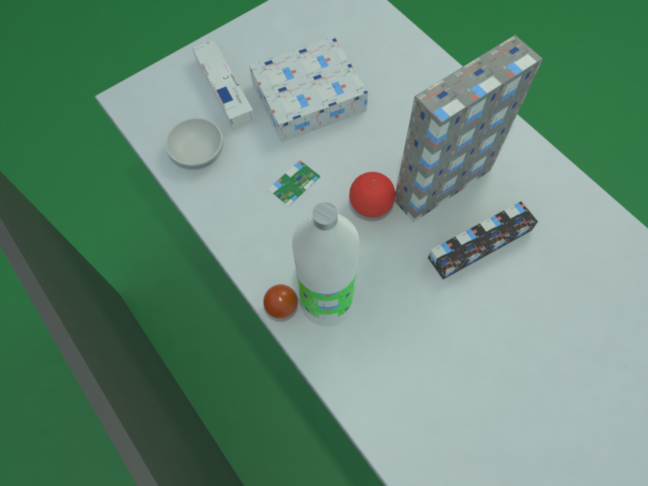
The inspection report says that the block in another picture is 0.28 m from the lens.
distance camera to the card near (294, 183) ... 1.05 m
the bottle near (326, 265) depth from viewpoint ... 0.72 m
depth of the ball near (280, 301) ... 0.9 m
